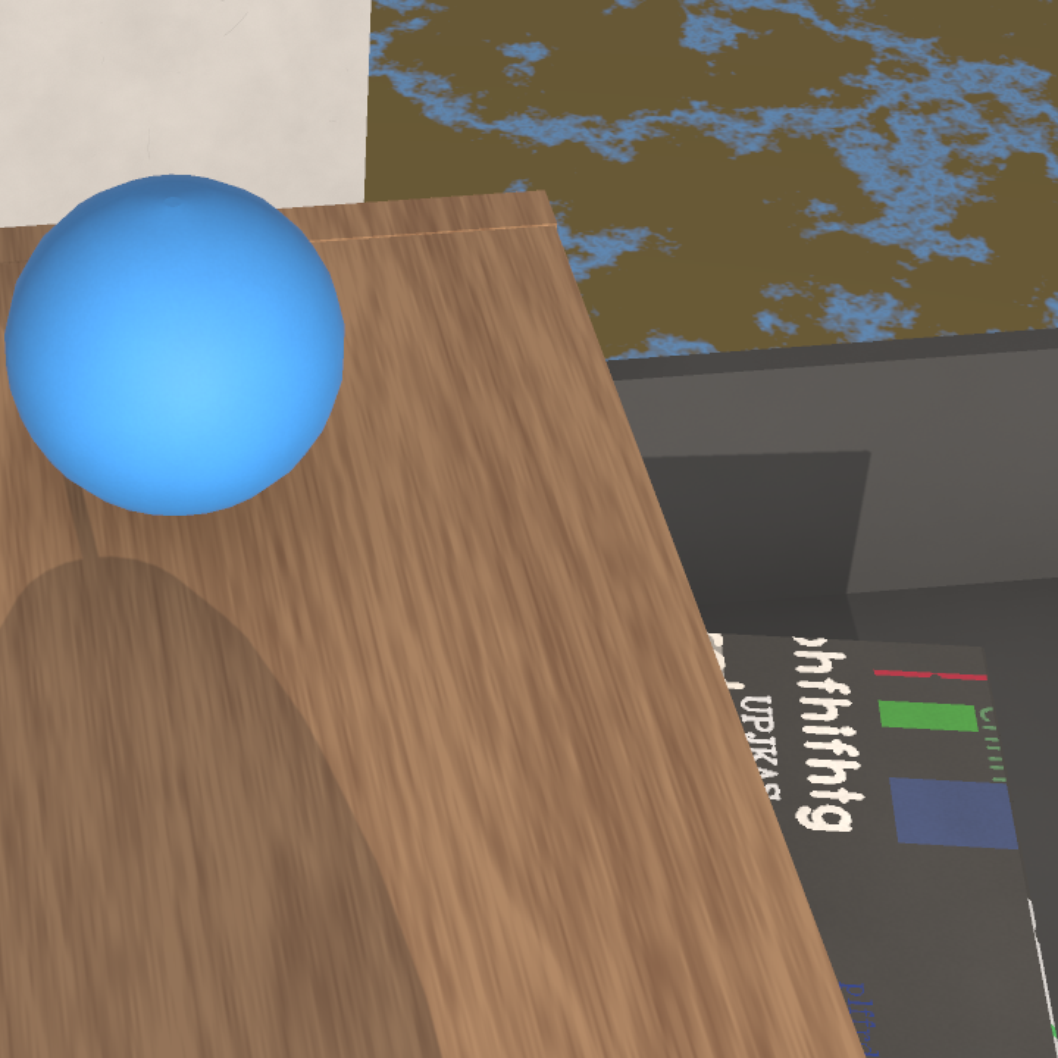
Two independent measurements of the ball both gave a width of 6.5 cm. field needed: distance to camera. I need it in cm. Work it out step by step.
Real span = 6.5 cm, as given
Opposite edges: (5, 345), (343, 345)
Apparent span = 343 - 5 = 338 px
Focal length ≈ 2920 px
Distance = focal length × real span / apparent span = 2920 × 6.5 / 338 = 56.2 cm
